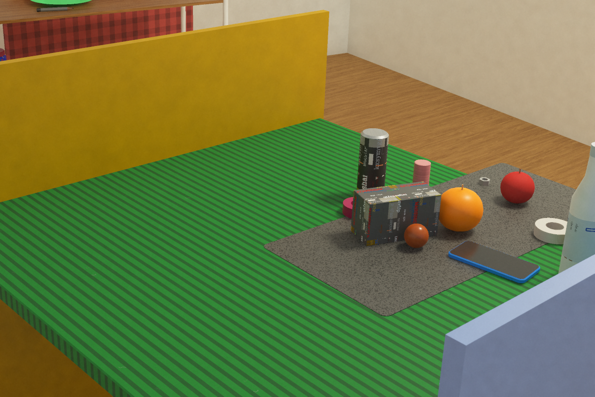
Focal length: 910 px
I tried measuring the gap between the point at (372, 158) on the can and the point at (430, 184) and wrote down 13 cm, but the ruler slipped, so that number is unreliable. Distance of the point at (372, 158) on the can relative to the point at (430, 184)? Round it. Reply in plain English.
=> It comes to 19 cm.
